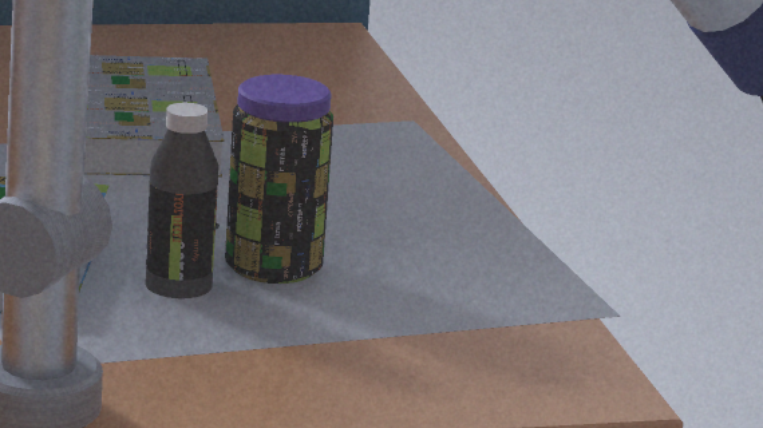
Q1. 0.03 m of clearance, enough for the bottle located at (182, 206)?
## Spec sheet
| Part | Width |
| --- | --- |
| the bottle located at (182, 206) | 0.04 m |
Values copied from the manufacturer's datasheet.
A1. no

